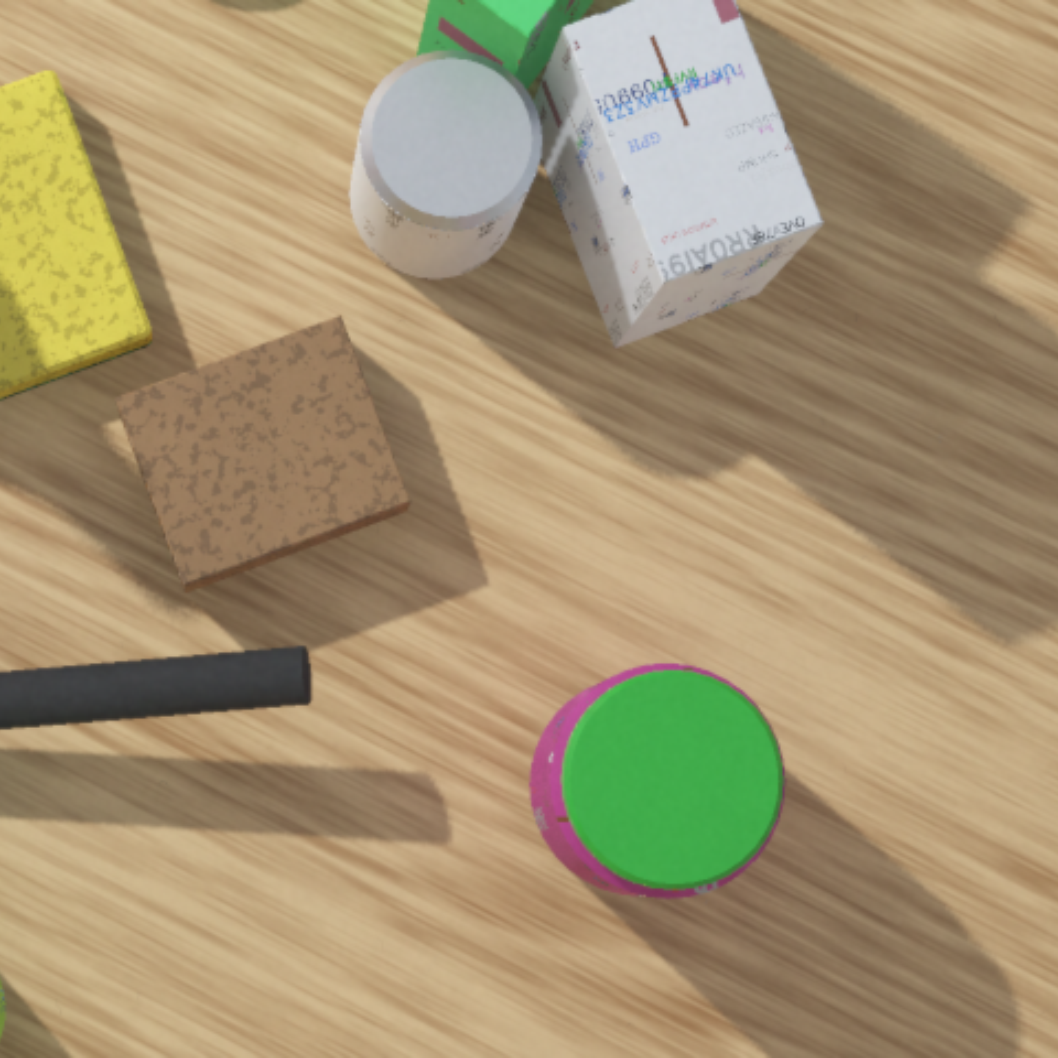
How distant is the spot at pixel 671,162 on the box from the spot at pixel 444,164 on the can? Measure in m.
0.09 m
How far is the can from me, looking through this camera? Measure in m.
1.34 m
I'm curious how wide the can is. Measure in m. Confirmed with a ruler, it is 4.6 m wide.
I think there's been a mix-up: it looks like 0.06 m, not 4.6 m.
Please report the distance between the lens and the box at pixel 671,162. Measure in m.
1.3 m
